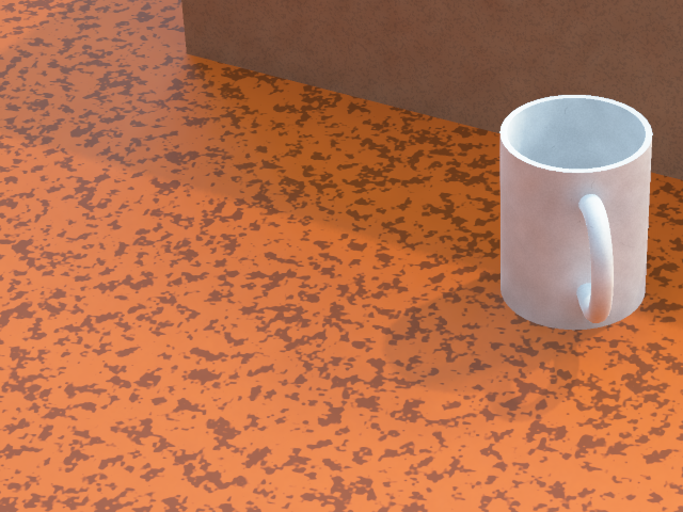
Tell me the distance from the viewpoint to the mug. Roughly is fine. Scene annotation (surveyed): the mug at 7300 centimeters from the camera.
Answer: That 7300 centimeters doesn't fit this picture. I'd estimate 95 centimeters.
